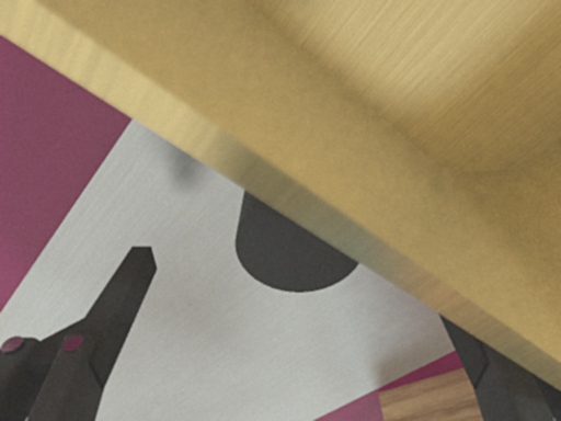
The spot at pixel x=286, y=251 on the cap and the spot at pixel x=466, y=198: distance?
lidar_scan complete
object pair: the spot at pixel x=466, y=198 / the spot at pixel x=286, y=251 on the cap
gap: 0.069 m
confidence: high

0.069 m

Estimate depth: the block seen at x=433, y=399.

0.247 m

